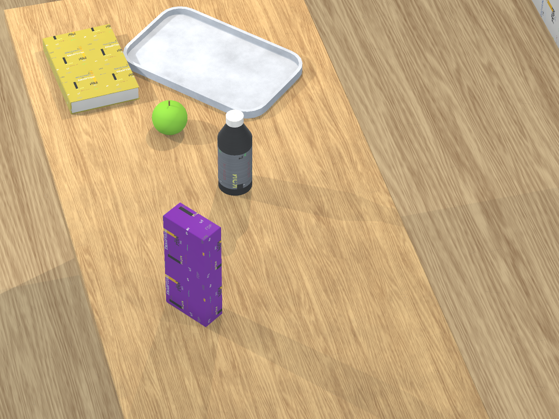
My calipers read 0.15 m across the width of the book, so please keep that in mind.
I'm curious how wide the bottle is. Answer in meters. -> 0.07
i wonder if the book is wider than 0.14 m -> yes
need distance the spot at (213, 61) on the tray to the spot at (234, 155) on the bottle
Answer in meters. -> 0.41
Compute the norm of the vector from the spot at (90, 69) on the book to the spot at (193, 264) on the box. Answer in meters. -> 0.71
